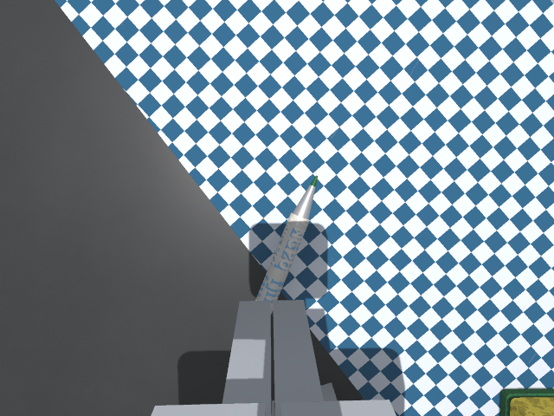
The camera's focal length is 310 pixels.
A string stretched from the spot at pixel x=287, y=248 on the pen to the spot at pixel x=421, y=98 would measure 10.2 cm.
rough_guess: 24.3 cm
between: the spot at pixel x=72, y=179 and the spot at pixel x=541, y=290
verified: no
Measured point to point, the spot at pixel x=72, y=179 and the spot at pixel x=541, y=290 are 25.3 cm apart.
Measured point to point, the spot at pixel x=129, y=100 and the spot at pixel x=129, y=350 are 13.2 cm apart.
